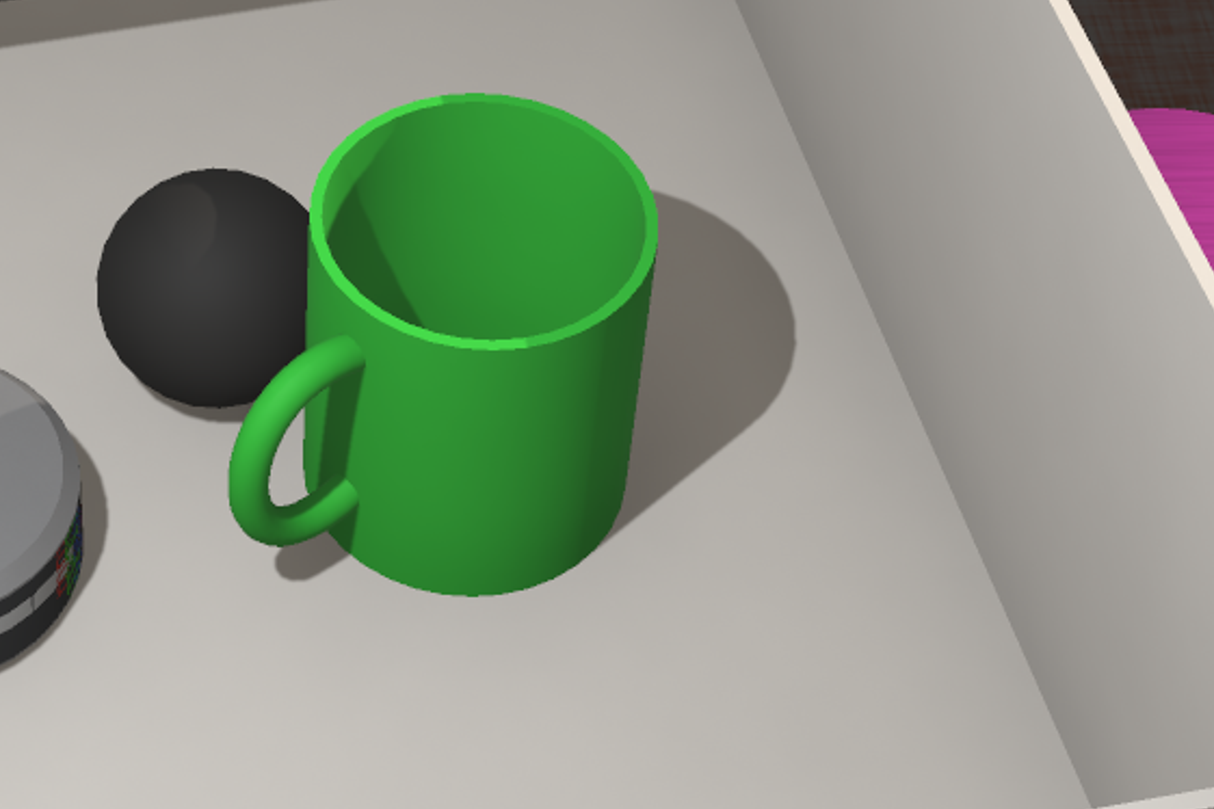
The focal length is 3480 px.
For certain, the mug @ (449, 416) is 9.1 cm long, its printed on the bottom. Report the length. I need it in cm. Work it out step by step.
Physical span ≈ 9.1 cm (your figure)
There's nothing to calculate: the length is 9.1 cm.
